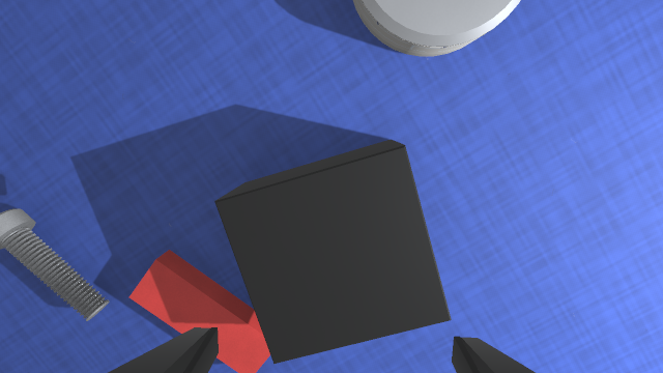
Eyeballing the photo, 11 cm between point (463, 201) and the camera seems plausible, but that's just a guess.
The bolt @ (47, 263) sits 21.1 cm from the camera.
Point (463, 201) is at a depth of 21.2 cm.
